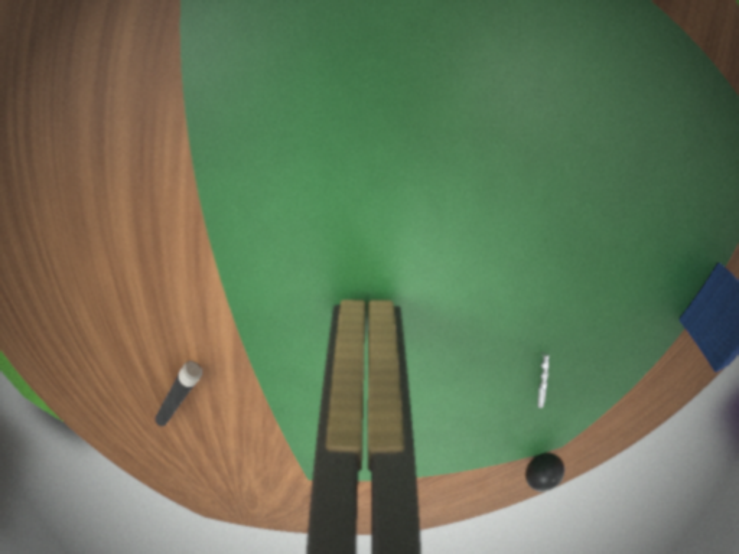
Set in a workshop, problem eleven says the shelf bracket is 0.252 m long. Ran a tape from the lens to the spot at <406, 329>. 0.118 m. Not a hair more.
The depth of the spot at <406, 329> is 0.118 m.
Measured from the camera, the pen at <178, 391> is 0.13 m away.
